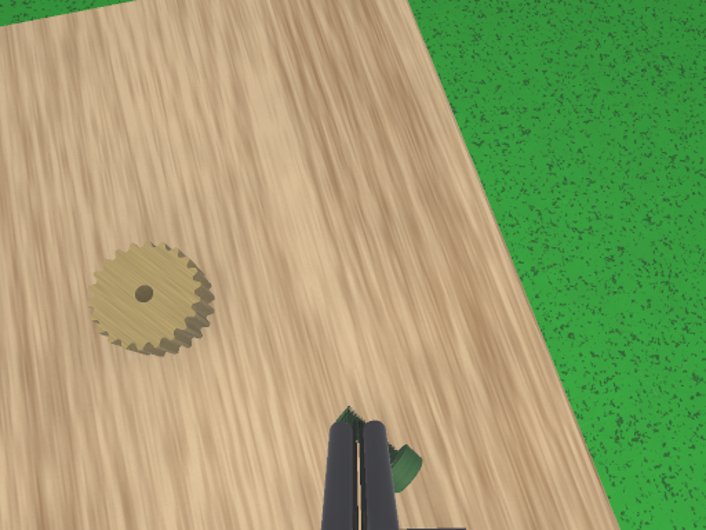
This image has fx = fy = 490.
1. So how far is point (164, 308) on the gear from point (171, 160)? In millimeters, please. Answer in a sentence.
In the real scene, point (164, 308) on the gear and point (171, 160) are separated by 74 mm, point to point.
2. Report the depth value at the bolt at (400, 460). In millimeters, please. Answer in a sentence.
Measured from the camera, the bolt at (400, 460) is 168 mm away.
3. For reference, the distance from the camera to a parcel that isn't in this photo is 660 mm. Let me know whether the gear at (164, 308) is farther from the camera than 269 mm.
no
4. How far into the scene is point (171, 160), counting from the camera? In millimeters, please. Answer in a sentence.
The z-distance from the camera to point (171, 160) is 211 mm.
